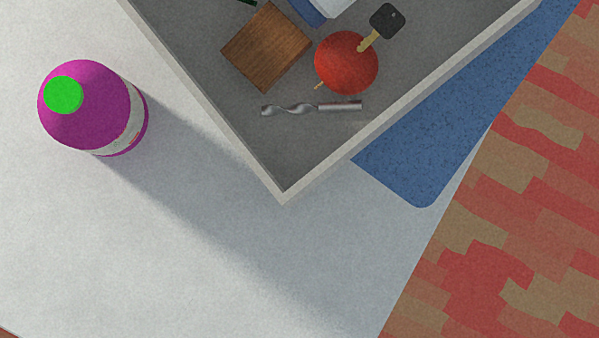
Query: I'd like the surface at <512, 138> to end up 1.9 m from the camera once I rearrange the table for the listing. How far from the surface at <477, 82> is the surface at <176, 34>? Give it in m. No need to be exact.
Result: 0.3
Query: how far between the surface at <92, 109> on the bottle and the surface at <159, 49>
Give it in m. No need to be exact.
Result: 0.1
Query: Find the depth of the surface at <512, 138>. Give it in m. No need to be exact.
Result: 2.9
